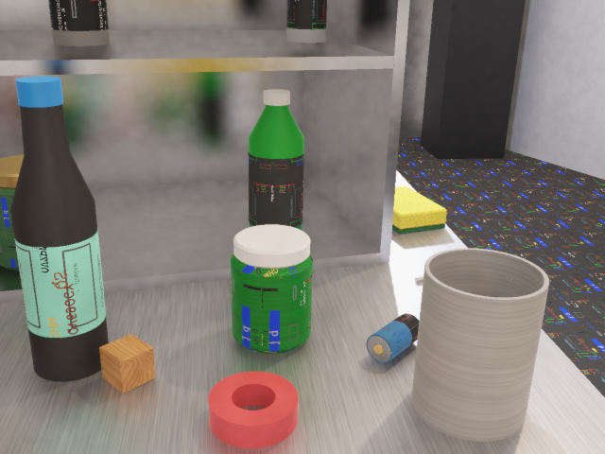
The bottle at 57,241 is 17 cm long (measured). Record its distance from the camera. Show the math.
Physical size = 17.0 cm (as stated)
Edges: (34, 76), (77, 379)
Size in pixels = √((77 − 34)² + (379 − 76)²) = 306 px
Focal length ≈ 650 px
Depth = focal length × physical size ÷ size in pixels = 650 × 17.0 ÷ 306 = 36.1 cm
